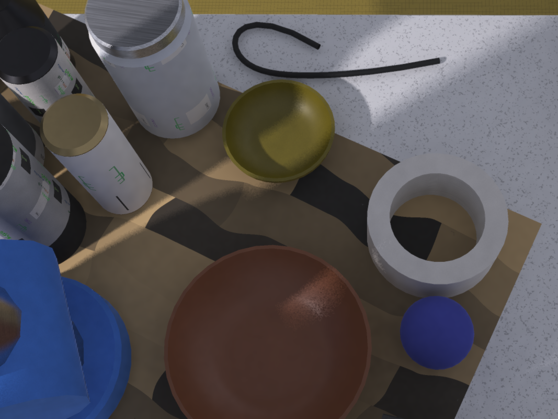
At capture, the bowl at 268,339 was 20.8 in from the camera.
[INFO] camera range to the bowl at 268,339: 20.8 in
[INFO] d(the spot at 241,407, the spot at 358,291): 4.6 in
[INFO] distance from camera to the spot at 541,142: 22.2 in
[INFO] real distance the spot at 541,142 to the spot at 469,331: 6.9 in
